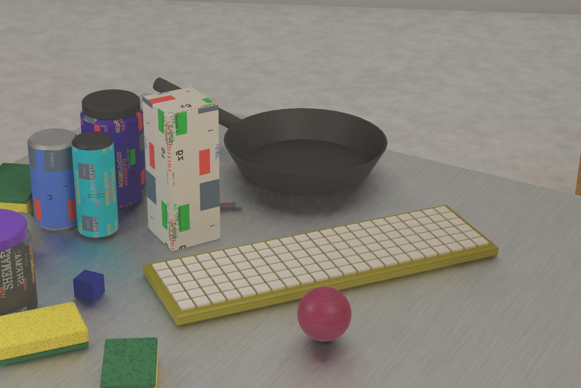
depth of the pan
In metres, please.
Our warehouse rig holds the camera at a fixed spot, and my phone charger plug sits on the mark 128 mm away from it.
1.8 meters
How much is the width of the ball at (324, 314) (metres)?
0.06 meters
